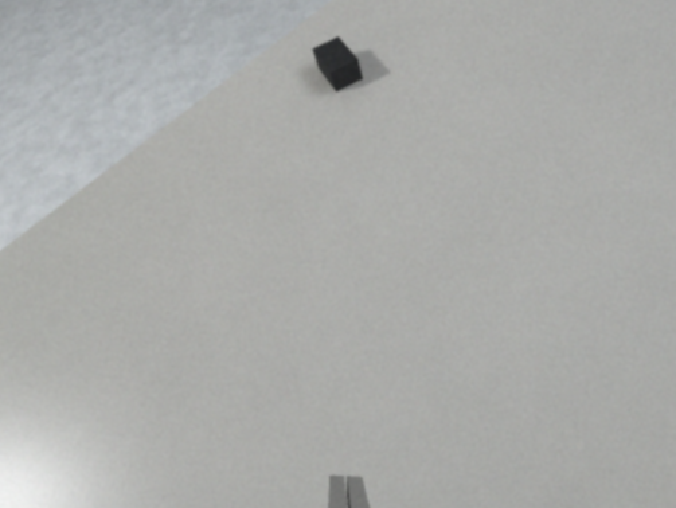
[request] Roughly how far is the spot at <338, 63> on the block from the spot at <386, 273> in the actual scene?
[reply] 169mm
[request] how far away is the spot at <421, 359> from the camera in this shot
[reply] 245mm
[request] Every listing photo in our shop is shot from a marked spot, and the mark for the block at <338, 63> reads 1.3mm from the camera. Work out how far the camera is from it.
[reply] I think there's been a mix-up: it looks like 358mm, not 1.3mm.
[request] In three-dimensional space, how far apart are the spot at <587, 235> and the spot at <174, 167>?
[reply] 271mm
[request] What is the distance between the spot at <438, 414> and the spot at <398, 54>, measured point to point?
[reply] 261mm
